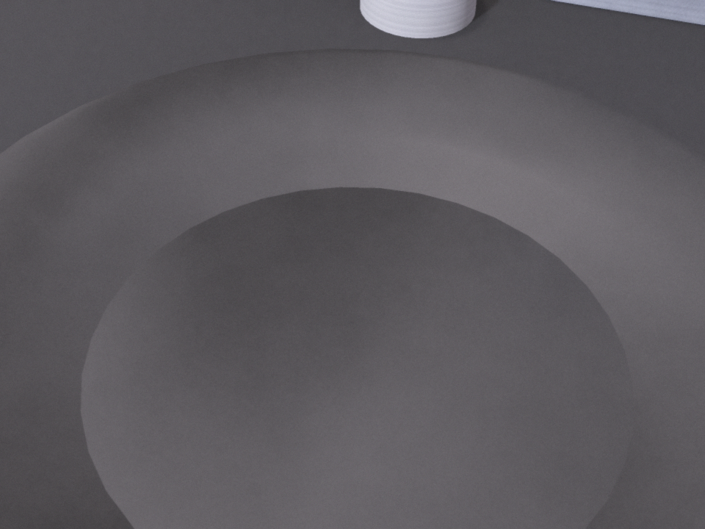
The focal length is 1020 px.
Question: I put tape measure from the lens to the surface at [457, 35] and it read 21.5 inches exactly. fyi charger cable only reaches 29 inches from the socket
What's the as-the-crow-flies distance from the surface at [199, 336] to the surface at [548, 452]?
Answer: 5.3 inches

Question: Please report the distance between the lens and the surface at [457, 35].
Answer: 21.5 inches from the camera.

